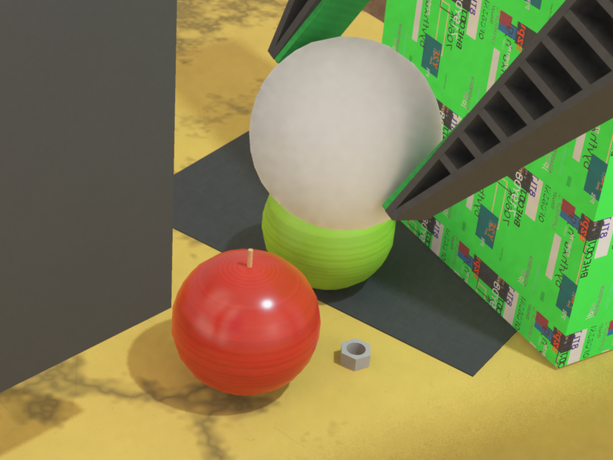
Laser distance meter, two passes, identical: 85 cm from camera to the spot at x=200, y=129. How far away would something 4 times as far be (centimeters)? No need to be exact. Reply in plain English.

Going by the figure you gave, it's 340 cm.

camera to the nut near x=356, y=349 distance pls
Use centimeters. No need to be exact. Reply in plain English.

It's 66 cm away.

